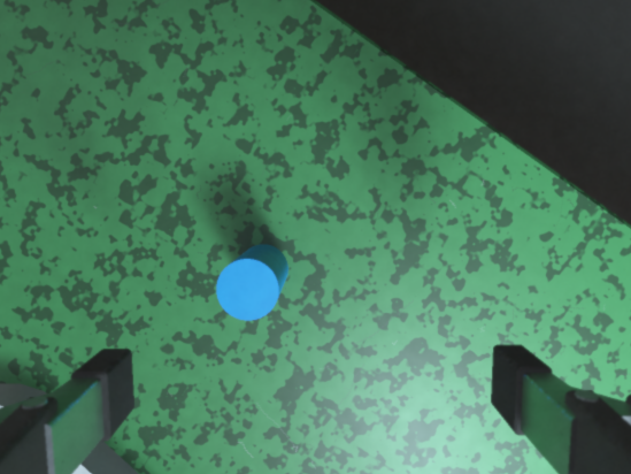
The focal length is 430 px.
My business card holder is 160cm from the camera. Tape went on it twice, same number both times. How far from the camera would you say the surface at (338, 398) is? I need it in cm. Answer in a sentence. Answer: Its depth is about 20.9cm.
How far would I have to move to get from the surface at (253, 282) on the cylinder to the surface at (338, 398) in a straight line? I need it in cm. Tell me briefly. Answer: Around 8.5cm, point to point.
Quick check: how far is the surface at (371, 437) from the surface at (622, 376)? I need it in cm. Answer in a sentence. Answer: It comes to 12.2cm.
